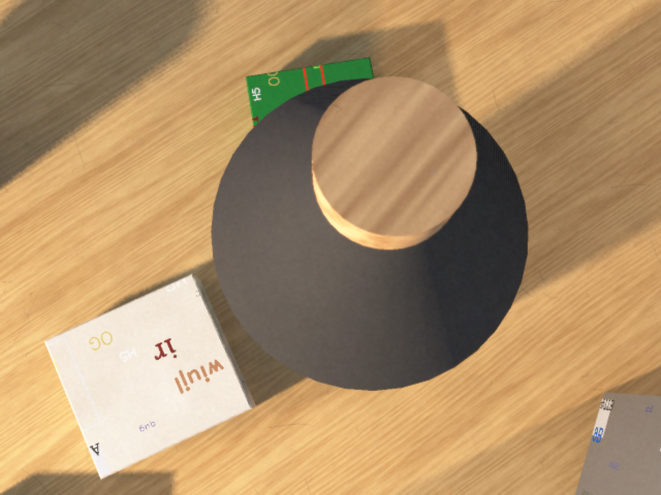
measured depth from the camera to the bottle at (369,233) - 14.7 centimetres
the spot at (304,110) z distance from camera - 20.8 centimetres
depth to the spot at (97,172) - 46.6 centimetres
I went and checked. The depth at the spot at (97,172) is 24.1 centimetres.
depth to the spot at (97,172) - 24.1 centimetres
